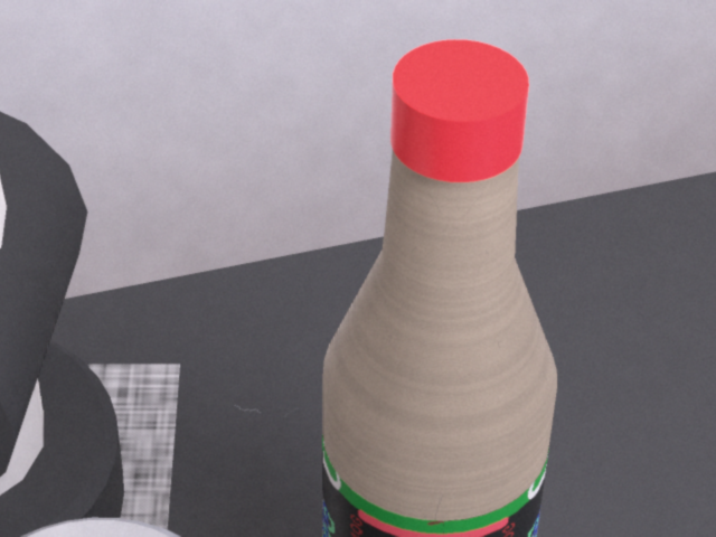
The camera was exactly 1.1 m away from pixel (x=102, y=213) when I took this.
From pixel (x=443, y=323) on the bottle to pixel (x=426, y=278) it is 0.014 m.
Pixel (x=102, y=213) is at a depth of 1.1 m.
